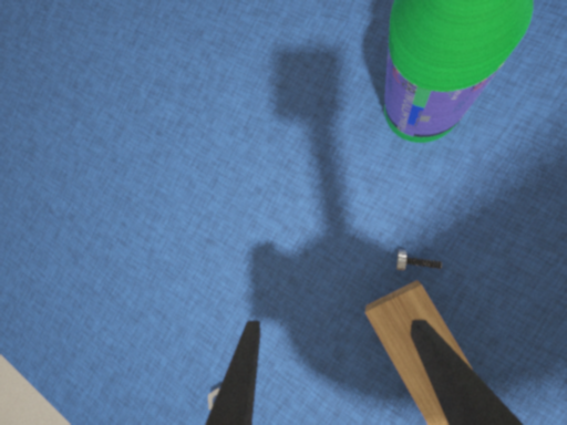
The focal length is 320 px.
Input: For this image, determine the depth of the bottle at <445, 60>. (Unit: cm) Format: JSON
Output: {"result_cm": 13}
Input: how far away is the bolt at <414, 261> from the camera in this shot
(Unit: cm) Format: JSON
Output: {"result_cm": 22.7}
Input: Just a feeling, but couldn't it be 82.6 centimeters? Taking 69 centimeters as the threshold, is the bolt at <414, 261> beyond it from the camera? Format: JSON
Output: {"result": false}
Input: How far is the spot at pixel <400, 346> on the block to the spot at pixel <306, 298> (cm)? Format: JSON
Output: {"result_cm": 7.5}
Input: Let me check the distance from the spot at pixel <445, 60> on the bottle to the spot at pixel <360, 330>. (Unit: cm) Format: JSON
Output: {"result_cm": 18.8}
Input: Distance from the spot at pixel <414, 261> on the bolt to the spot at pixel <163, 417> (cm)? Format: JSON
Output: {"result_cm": 25.2}
